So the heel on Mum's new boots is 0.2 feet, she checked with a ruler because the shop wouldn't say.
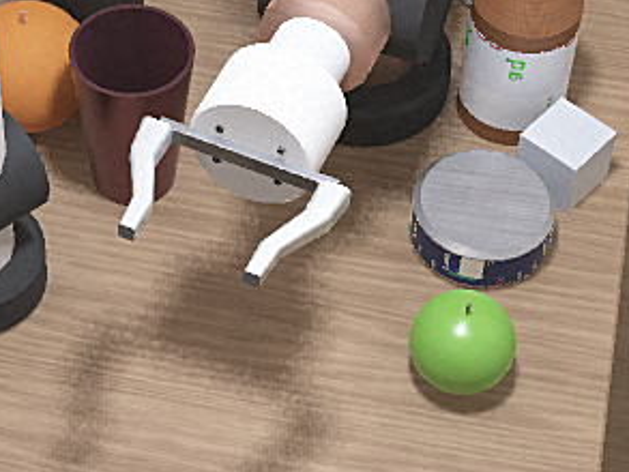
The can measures 0.3 feet across.
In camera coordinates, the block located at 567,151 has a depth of 4.3 feet.
